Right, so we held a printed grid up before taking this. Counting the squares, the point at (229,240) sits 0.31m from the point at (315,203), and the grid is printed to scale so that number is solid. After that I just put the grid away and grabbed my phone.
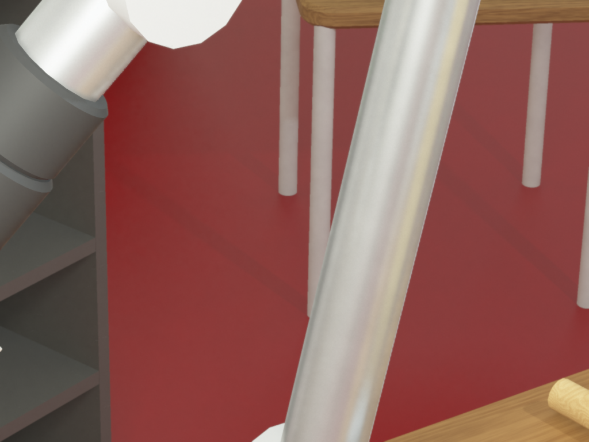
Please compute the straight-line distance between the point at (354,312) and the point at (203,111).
2.38m
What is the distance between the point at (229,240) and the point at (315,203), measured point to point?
0.31m
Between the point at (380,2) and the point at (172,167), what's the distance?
Straight line: 0.7m.
